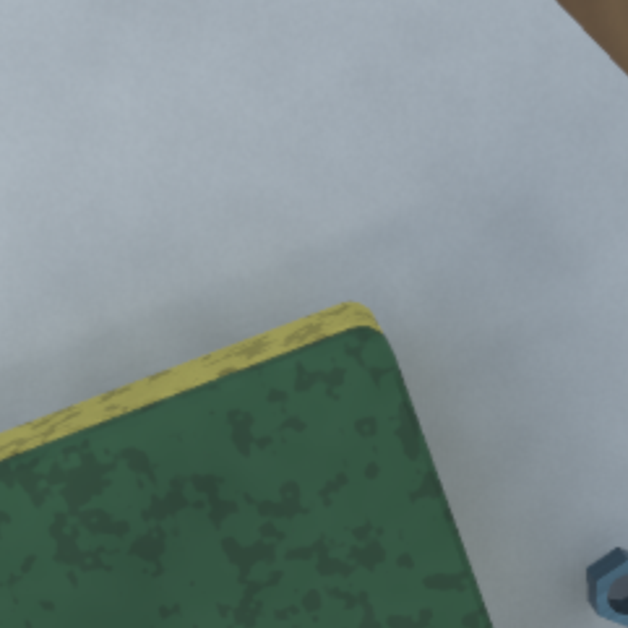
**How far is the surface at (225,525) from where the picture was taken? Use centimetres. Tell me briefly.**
It's 11.4 cm away.

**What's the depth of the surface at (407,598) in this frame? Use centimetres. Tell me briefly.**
Approximately 11.7 cm.

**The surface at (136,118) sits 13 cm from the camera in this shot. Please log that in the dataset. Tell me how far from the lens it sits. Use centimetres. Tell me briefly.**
You said it's 13 cm.

